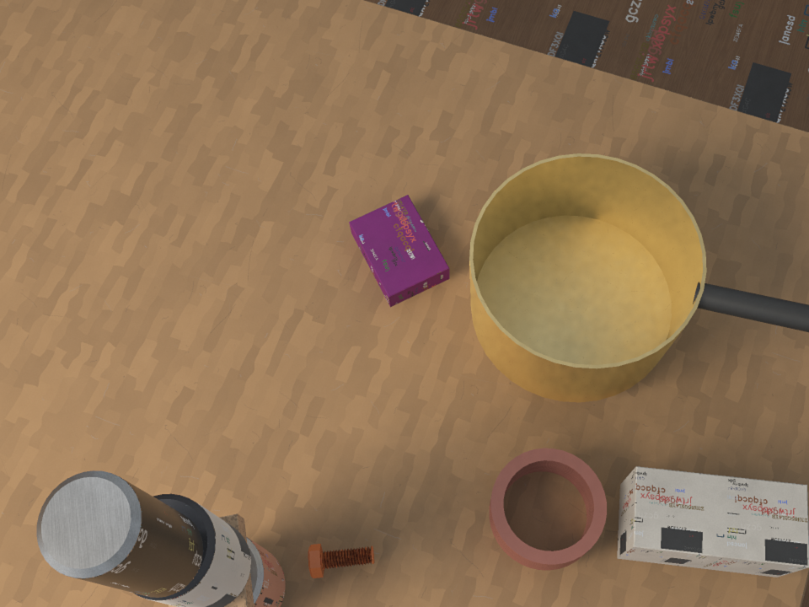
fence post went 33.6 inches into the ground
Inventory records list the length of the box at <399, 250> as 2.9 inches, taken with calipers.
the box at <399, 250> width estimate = 2.1 inches.
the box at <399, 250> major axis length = 2.9 inches.
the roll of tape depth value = 25.9 inches.
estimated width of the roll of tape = 3 inches.
